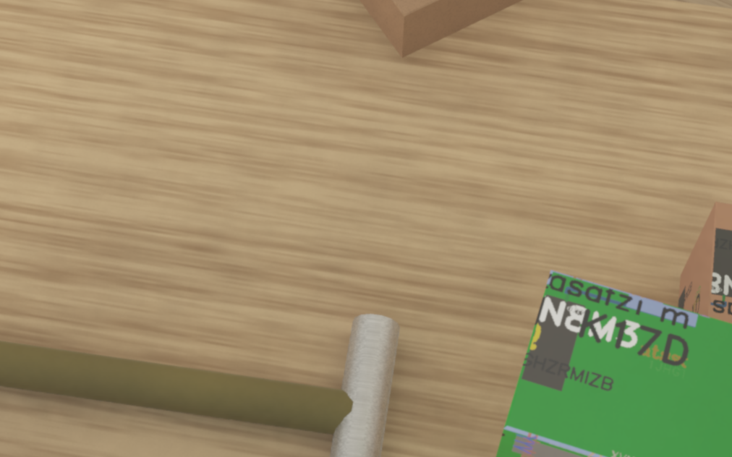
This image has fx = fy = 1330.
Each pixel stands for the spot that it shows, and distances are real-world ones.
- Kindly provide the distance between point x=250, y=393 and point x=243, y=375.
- 1.5cm
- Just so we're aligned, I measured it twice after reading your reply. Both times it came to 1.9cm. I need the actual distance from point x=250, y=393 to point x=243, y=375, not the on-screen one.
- 1.9cm
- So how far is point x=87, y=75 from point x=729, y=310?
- 52.5cm
